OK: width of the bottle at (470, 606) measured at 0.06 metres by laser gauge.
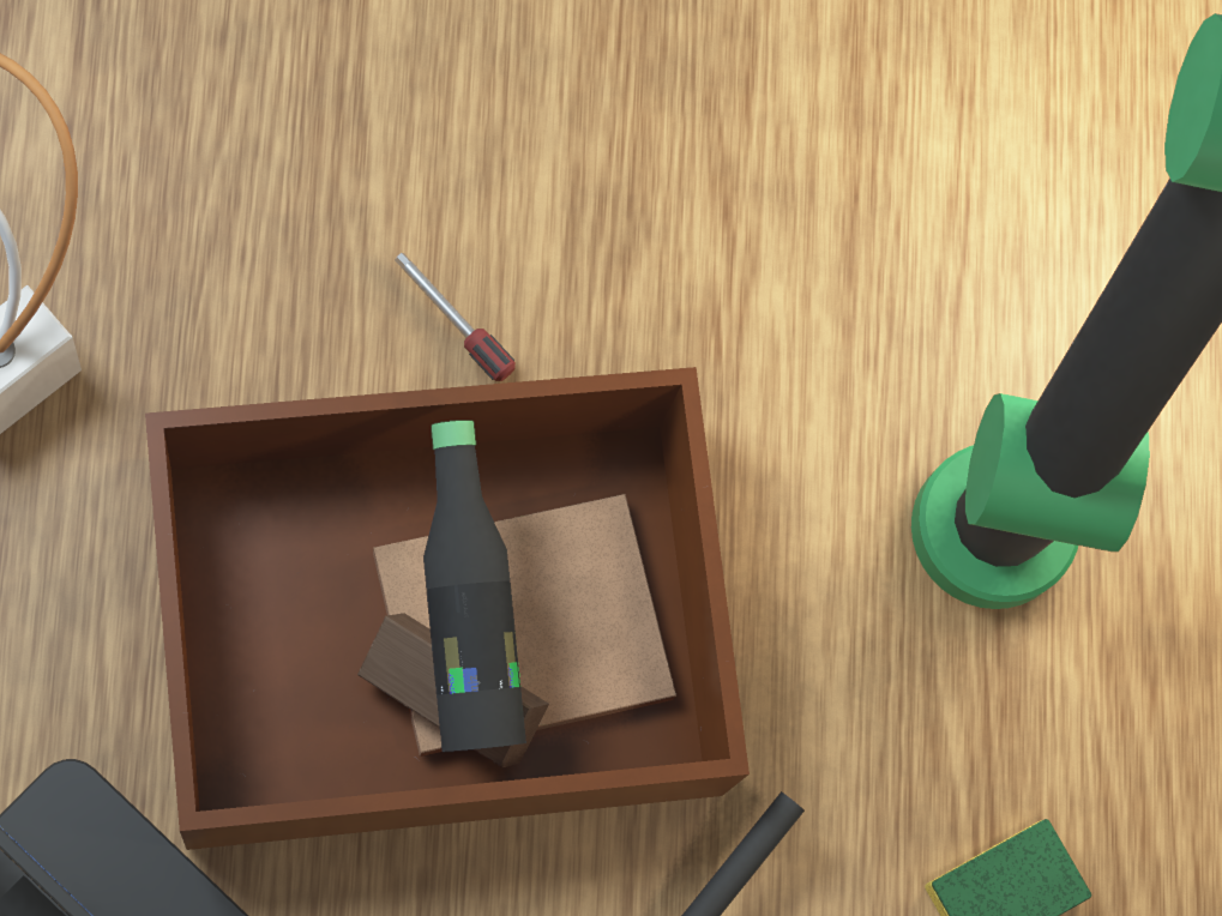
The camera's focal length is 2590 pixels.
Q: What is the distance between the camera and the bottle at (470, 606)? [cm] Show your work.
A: True size ~ 6.0 cm (from the question)
Opposite edges: (425, 588), (509, 580)
Size in the image = sqrt((509 - 425)**2 + (588 - 580)**2) = 84 px
Depth = focal length * true size / size in the image = 2590 * 6.0 / 84 = 185.0 cm
